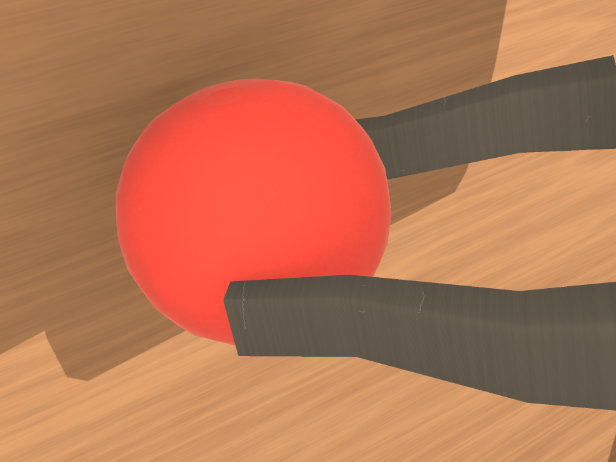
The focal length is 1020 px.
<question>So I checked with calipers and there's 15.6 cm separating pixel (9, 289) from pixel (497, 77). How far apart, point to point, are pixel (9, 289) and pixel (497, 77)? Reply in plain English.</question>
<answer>15.6 cm, going by the figure you gave.</answer>
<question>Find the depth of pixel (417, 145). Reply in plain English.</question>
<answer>The camera is 23.5 cm from pixel (417, 145).</answer>
